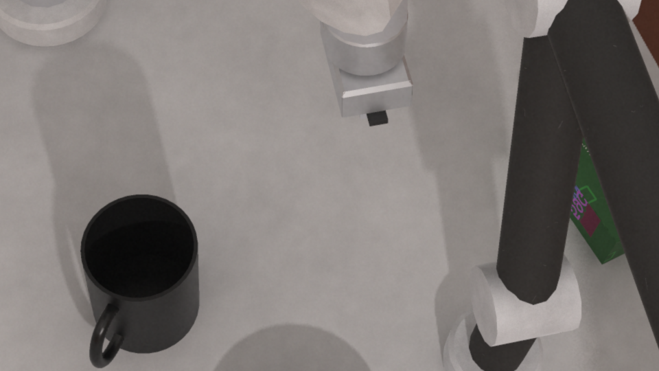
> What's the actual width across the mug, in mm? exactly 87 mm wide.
87 mm
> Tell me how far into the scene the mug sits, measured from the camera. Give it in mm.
About 1063 mm
